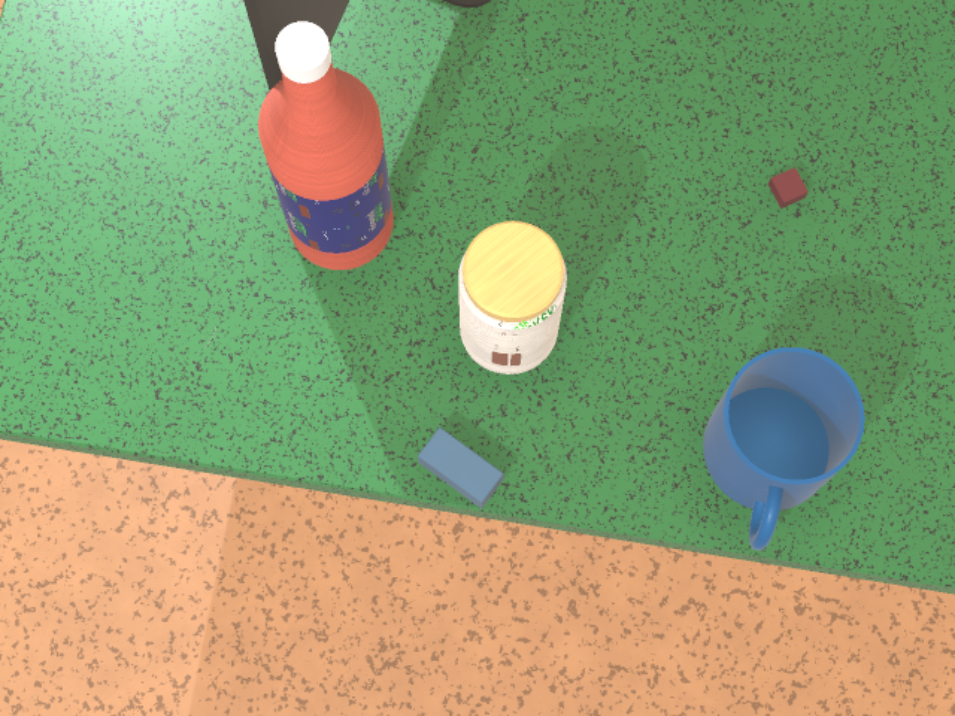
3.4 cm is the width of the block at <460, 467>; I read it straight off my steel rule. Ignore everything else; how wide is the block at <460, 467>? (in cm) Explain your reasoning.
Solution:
Physical span = 3.4 cm (as stated)
Answer: 3.4 cm
